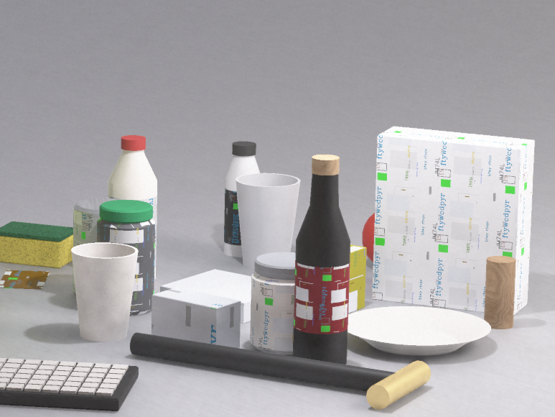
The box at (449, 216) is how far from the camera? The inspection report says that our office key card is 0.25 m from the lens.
~3.7 m
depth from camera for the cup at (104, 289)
~3.52 m
